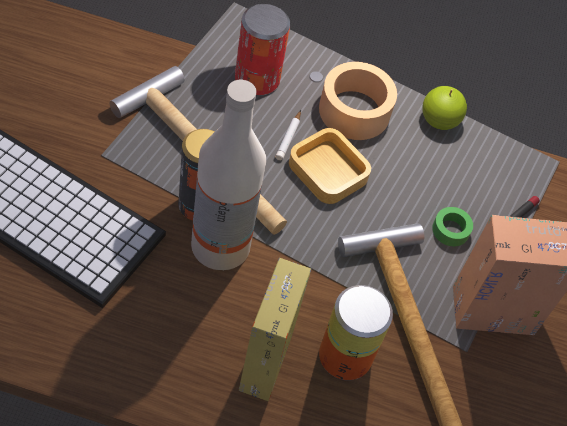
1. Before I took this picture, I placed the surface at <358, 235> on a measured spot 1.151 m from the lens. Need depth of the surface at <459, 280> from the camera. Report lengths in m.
1.13
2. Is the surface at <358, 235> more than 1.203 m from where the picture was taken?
No
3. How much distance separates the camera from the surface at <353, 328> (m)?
0.983
